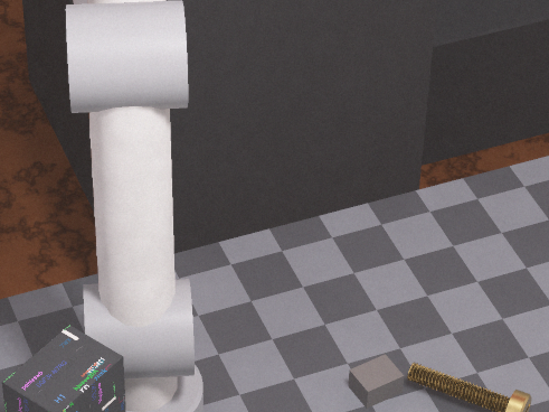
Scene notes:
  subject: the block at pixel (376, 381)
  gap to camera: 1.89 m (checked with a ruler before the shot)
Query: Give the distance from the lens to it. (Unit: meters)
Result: 1.89 m
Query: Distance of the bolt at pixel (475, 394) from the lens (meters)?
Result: 1.88 m
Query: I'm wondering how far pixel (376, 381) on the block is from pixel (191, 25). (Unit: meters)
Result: 0.85 m
